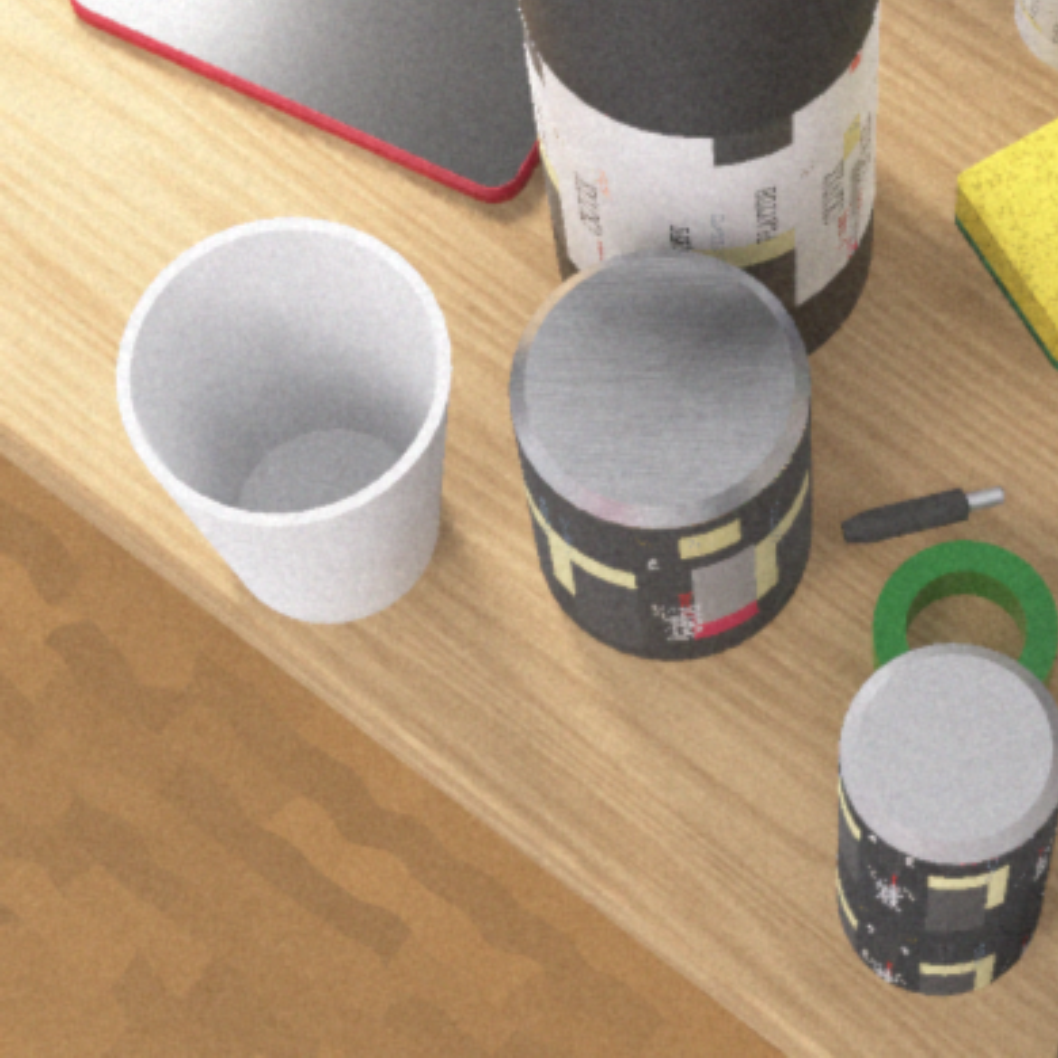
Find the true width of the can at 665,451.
71 millimetres, roughly.
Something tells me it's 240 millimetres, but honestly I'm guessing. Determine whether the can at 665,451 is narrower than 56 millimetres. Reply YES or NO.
NO
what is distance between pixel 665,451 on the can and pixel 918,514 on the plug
It's about 121 millimetres.
